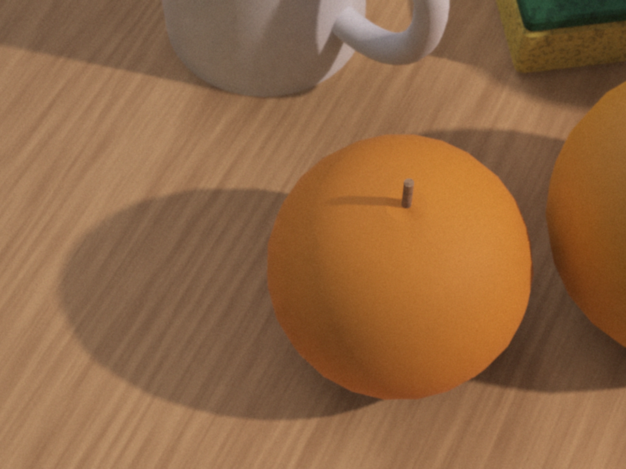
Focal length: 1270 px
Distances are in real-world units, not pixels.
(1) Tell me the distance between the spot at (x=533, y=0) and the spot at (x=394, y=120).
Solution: 2.3 inches.
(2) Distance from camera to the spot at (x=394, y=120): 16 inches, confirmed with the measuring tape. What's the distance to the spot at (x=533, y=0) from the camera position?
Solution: 15.5 inches.
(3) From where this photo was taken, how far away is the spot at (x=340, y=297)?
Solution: 12.3 inches.
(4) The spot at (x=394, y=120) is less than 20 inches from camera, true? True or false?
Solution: True.
